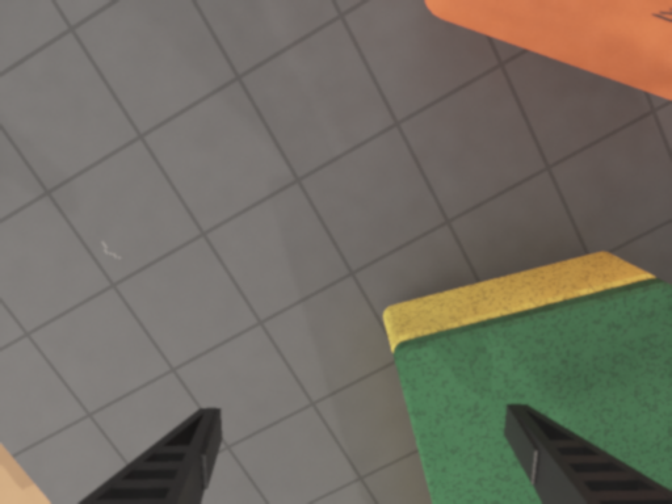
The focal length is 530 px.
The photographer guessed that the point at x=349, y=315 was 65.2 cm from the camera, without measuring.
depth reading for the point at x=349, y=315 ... 16.5 cm.
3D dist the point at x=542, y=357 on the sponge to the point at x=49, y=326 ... 14.3 cm.
